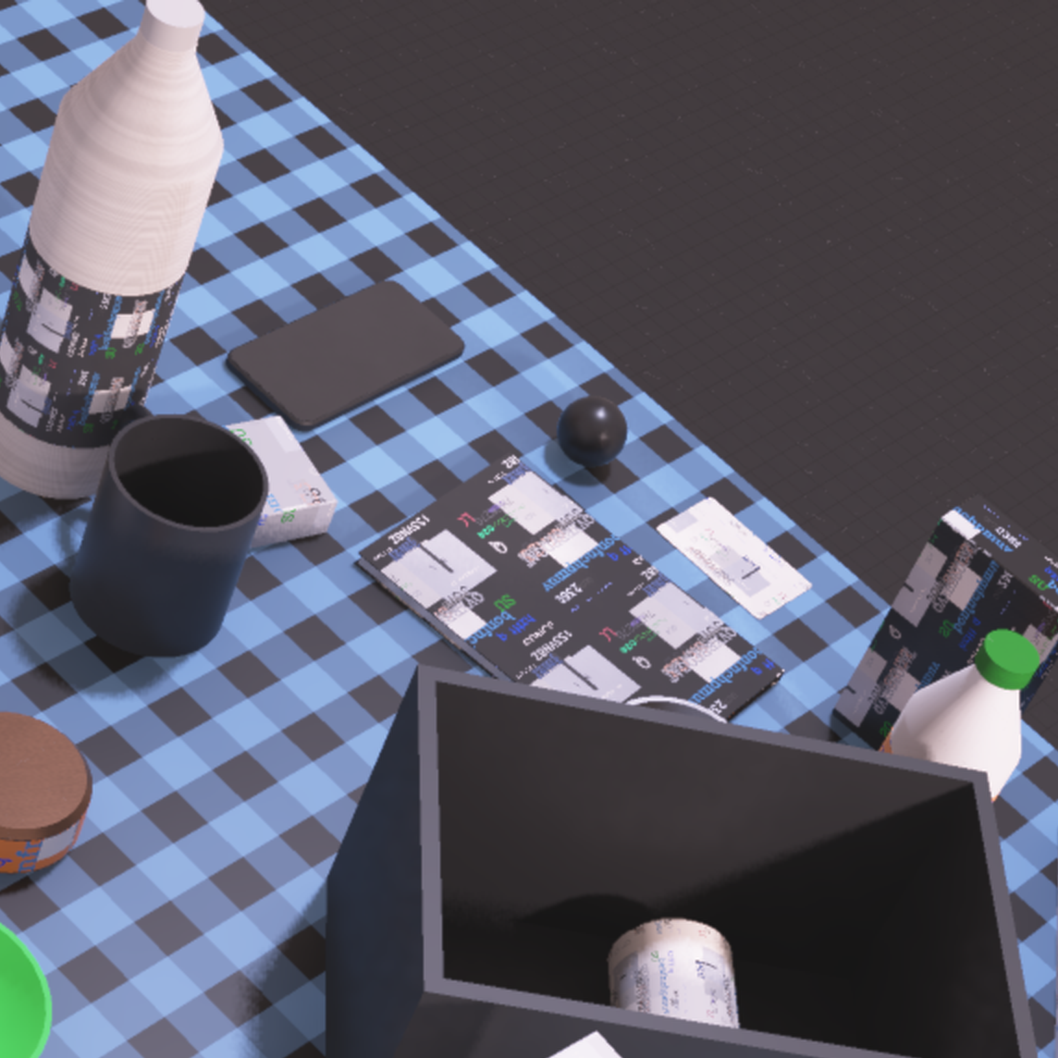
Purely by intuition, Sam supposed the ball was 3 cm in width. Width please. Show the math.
Distance from the camera ≈ 197.7 cm
Endpoints: (557, 430), (626, 430)
Size in pixels = 626 - 557 = 69 px
Focal length ≈ 3300 px
Real size = distance from the camera · size in pixels / focal length = 197.7 · 69 / 3300 = 4.1 cm
